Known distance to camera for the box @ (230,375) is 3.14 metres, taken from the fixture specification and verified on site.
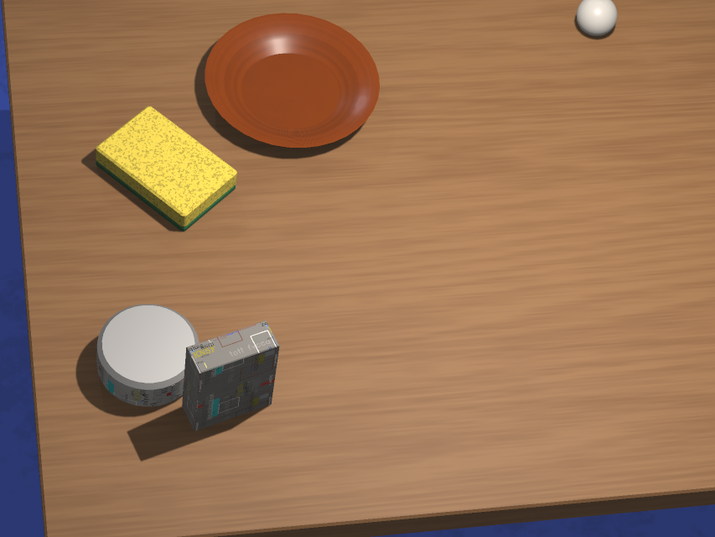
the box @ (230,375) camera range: 3.14 metres
